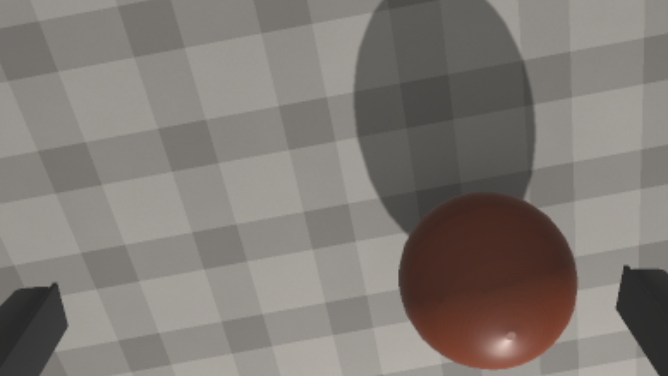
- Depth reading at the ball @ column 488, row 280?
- about 0.165 m
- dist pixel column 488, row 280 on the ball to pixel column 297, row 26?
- about 0.088 m
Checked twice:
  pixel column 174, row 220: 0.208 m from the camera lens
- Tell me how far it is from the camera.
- 0.208 m
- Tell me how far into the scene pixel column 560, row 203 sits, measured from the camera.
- about 0.211 m
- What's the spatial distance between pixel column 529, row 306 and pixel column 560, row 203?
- about 0.057 m
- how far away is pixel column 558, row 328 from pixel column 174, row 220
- about 0.122 m
